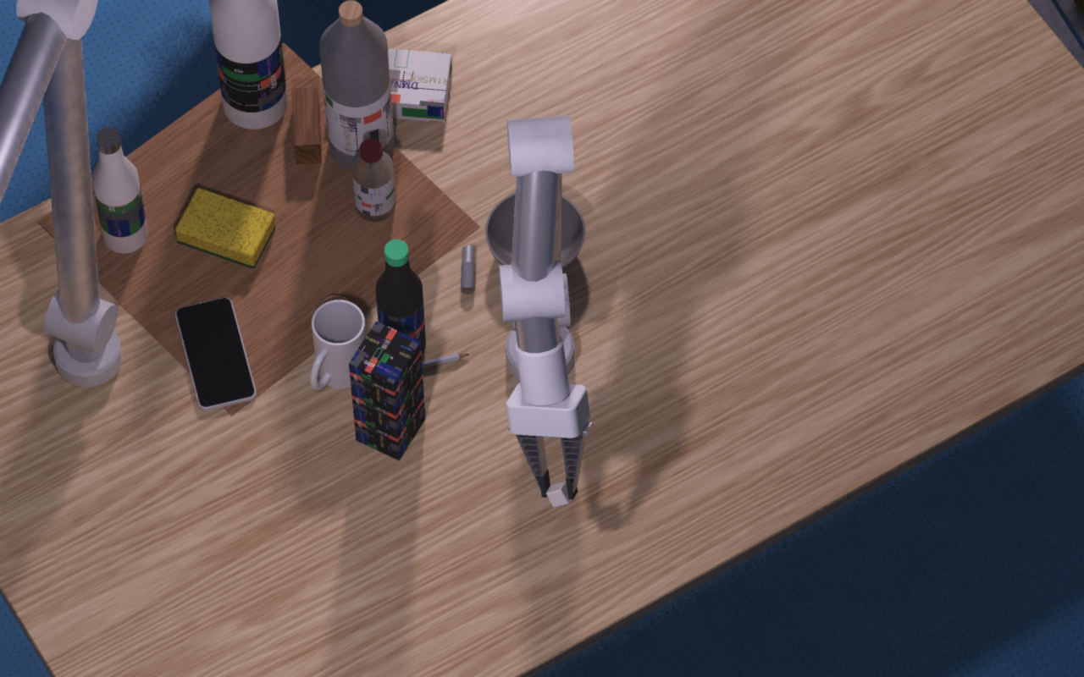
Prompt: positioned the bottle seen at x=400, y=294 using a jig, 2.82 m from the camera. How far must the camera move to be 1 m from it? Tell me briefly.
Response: That comes to 1.82 m.

